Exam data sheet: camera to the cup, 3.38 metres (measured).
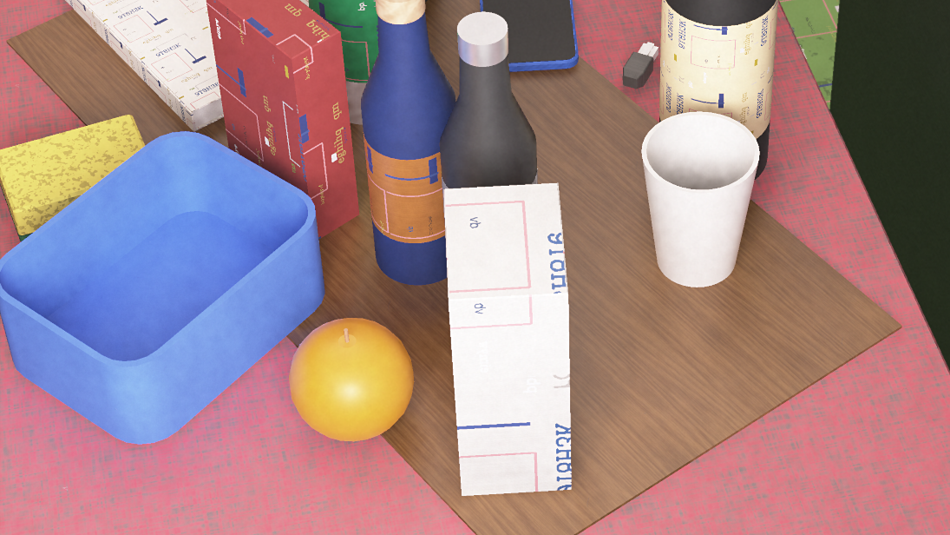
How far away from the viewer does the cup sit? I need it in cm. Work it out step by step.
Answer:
Depth = 338.0 cm (your figure)
No estimate is needed, so the answer is 338.0 cm.
